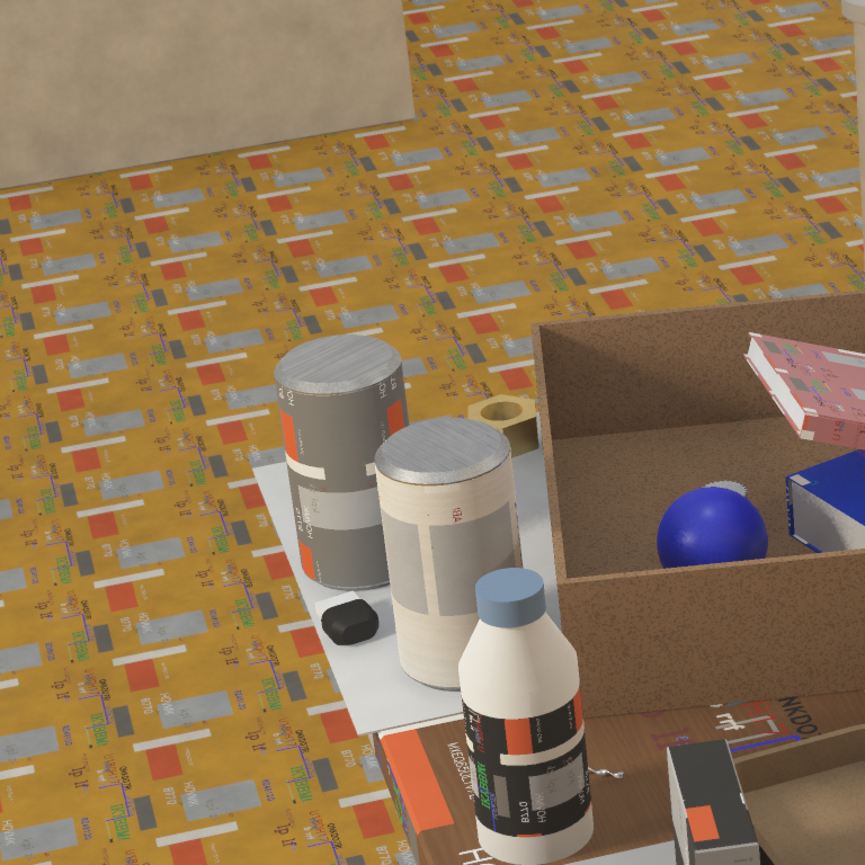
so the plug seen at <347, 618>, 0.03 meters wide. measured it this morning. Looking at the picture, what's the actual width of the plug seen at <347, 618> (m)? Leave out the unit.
0.03
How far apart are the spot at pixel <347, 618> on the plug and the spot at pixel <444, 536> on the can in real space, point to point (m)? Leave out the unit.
0.12
